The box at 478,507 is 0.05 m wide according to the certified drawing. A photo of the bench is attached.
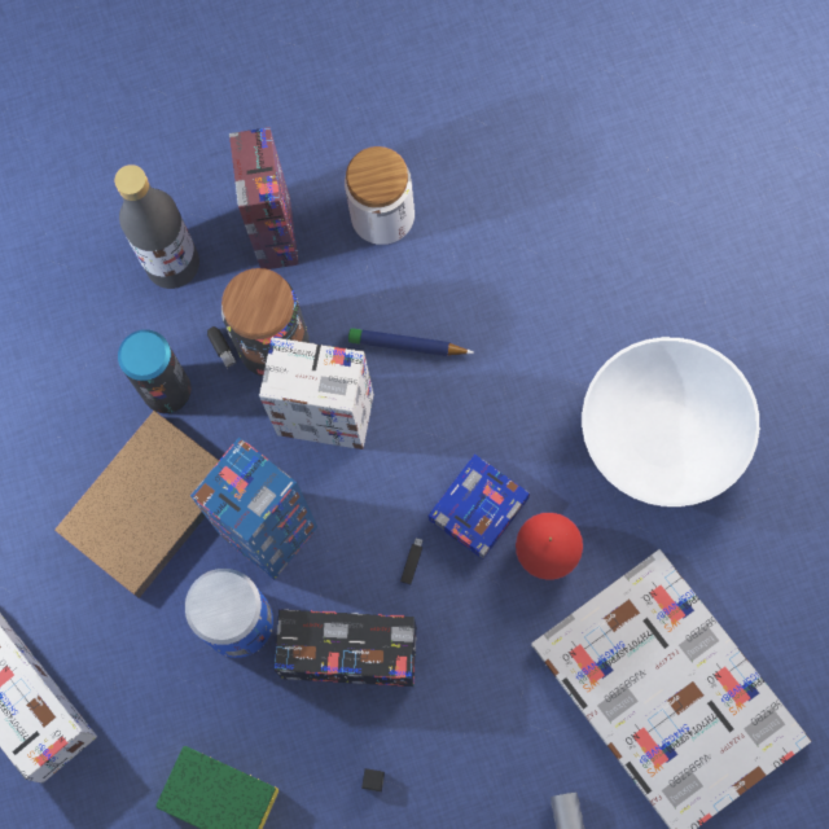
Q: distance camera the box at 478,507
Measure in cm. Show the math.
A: True size = 5.0 cm (from the question)
Endpoints: (450, 485), (506, 527)
Apparent size = √((506 - 450)² + (527 - 485)²) = 70 px
Focal length ≈ 1710 px
Distance = focal length · true size / apparent size = 1710 · 5.0 / 70 = 122.1 cm
